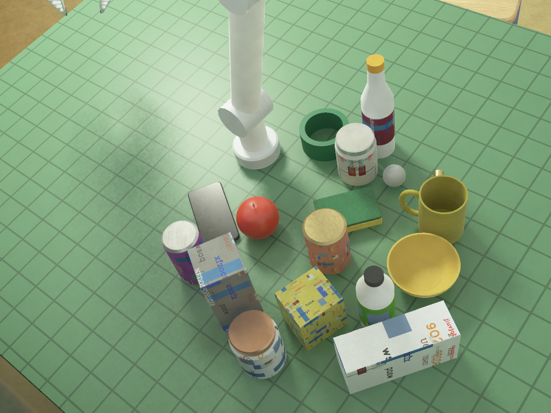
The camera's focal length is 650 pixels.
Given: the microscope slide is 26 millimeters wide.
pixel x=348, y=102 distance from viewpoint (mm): 1376
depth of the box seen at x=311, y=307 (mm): 1016
